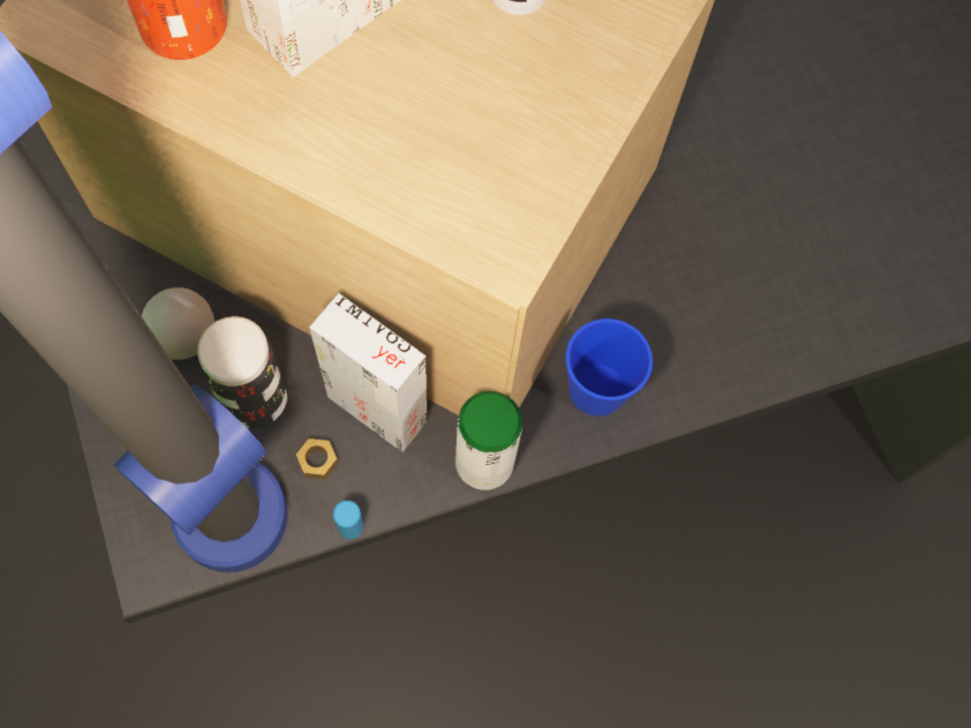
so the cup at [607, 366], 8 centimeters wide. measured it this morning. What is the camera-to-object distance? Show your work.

Physical size ≈ 8.0 cm (from the question)
Edge pixels: (571, 397), (637, 331)
Size in the image = sqrt((637 - 571)^2 + (397 - 331)^2) = 93 px
Focal length ≈ 1220 px
Depth = focal length * physical size / size in the image = 1220 * 8.0 / 93 = 104.9 cm
